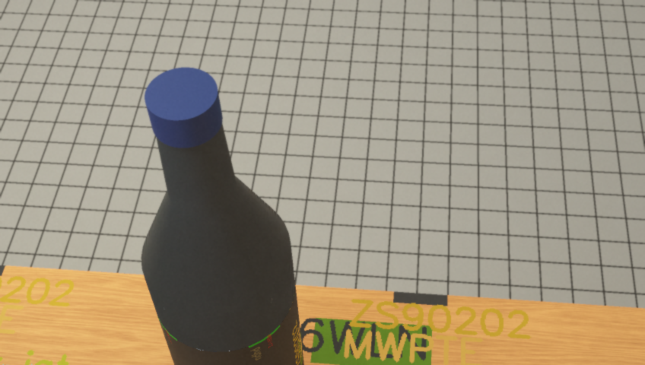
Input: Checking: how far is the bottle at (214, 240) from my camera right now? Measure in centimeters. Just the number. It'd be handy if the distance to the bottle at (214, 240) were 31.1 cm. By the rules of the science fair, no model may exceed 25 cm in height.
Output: 42.5
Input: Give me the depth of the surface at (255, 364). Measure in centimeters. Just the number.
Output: 49.1
